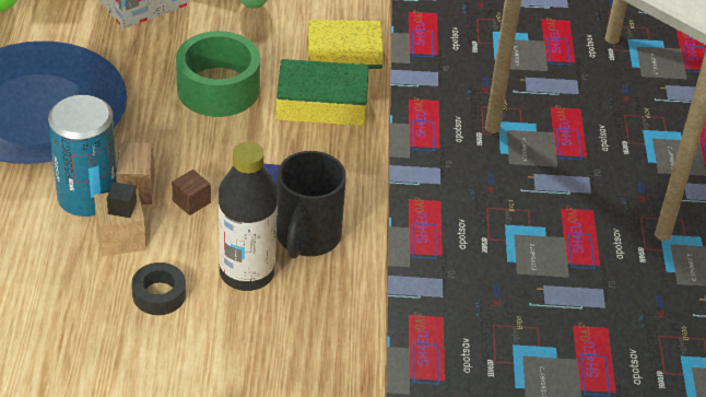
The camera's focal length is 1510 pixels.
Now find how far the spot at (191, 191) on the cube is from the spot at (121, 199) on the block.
Around 0.3 feet.
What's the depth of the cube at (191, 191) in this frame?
Around 5.2 feet.
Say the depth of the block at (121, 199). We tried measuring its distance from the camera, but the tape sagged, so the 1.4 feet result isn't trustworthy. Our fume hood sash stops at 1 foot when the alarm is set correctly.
Around 5 feet.
